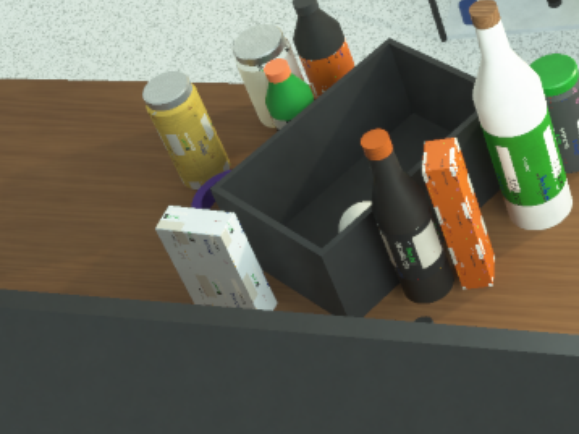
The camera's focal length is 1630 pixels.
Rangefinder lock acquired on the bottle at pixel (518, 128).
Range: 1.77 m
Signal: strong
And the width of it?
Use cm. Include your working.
Depth: about 177.0 cm, as given
Opposite edges: (480, 123), (545, 104)
Apparent size = sqrt((545 - 480)^2 + (123 - 104)^2) = 68 px
Real size = depth * apparent size / focal length = 177.0 * 68 / 1630 = 7.4 cm
